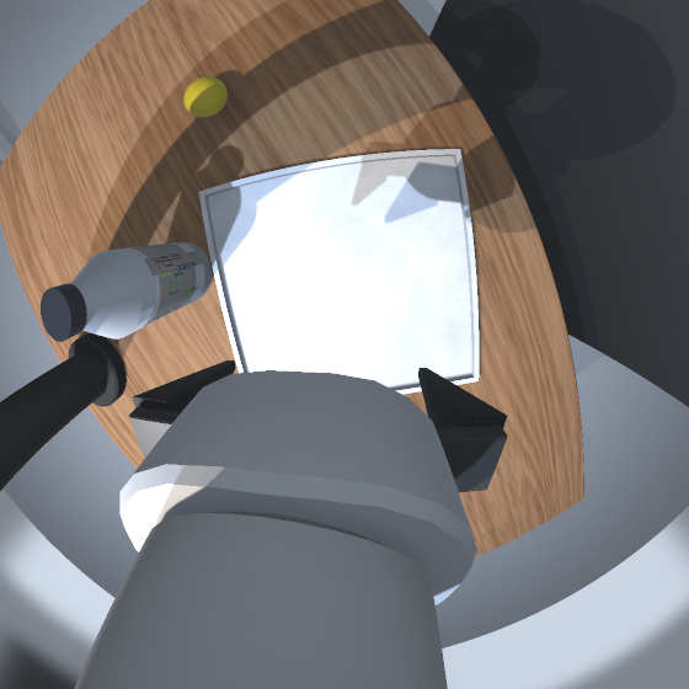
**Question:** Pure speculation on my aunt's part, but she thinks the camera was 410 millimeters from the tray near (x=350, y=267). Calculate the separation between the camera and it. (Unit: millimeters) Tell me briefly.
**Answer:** 269 millimeters from the camera.

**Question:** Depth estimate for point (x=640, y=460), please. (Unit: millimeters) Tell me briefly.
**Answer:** About 1493 millimeters from the camera.

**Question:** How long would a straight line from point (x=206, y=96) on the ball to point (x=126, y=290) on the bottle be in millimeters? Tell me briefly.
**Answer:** Estimated: 177 millimeters.

